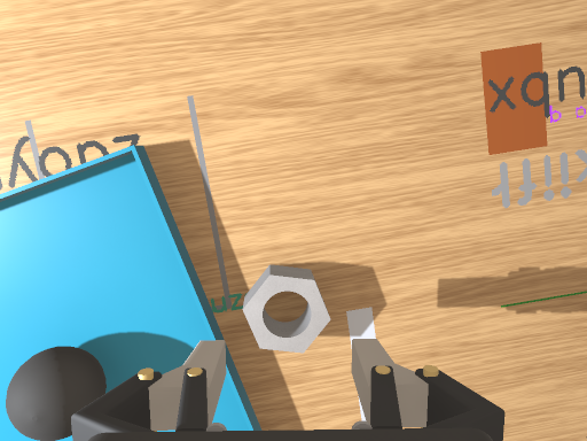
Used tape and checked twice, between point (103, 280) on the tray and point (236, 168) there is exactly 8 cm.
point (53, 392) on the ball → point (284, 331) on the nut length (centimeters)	10
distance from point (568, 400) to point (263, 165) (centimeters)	20
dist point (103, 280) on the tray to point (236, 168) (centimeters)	8
